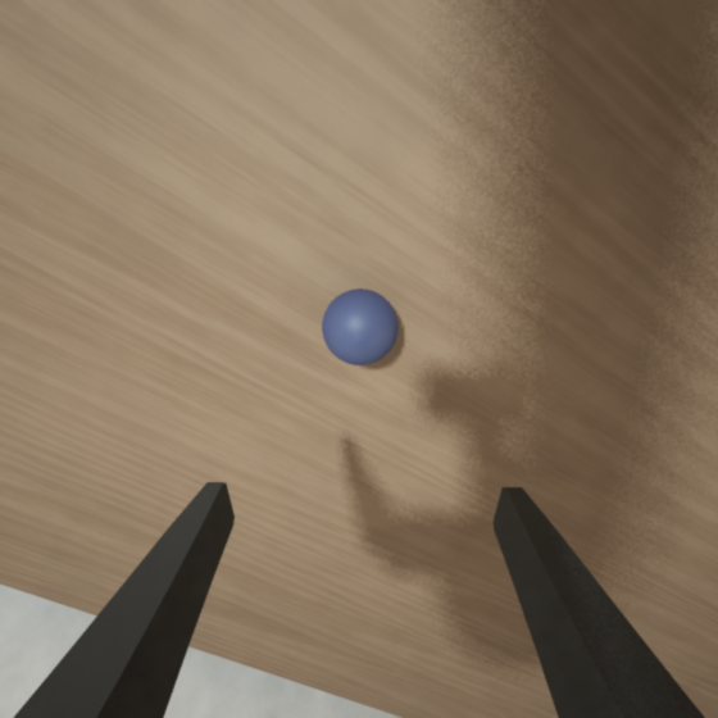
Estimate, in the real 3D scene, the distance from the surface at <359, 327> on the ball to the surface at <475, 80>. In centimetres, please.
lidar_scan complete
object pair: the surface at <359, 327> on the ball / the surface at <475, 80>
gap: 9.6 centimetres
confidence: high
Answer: In the real scene, the surface at <359, 327> on the ball and the surface at <475, 80> are separated by 9.6 centimetres, point to point.
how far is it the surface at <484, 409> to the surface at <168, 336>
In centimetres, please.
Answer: The segment joining the surface at <484, 409> and the surface at <168, 336> has a length of 17.2 centimetres.
